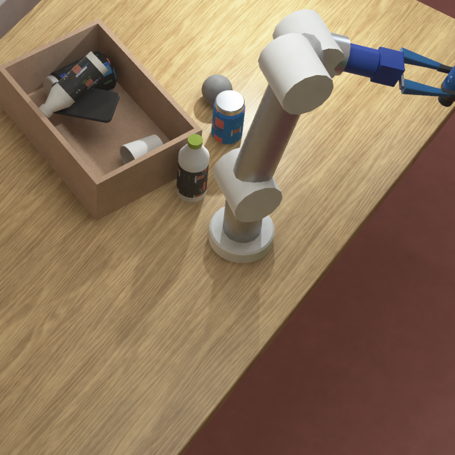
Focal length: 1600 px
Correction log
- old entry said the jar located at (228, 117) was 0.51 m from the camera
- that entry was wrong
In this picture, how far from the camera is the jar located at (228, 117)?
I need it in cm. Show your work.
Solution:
Real size ≈ 11.5 cm
Opposite edges: (225, 143), (231, 90)
Apparent size = √((231 − 225)² + (143 − 90)²) = 53 px
Depth = focal length × real size ÷ apparent size = 1600 × 11.5 ÷ 53 = 347.2 cm
